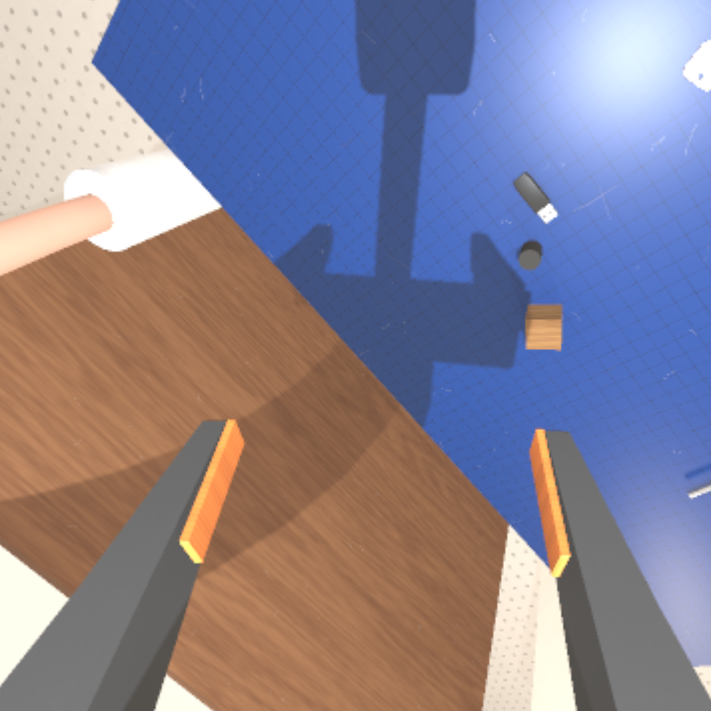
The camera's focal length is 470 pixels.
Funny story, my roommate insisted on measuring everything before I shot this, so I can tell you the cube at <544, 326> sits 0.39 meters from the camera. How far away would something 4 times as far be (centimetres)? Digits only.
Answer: 156
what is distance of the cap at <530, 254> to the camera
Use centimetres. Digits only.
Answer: 36.8
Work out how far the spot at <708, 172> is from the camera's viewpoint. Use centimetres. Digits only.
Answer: 30.6
